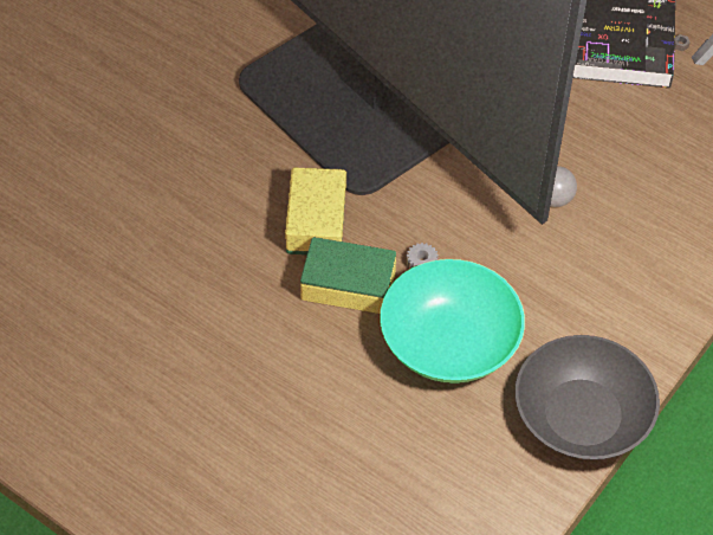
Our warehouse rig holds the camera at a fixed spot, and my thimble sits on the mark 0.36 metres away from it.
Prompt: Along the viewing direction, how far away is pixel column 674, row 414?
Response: 2.6 metres

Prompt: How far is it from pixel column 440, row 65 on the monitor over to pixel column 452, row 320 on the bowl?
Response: 0.25 metres

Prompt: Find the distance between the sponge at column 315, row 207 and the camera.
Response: 1.68 metres

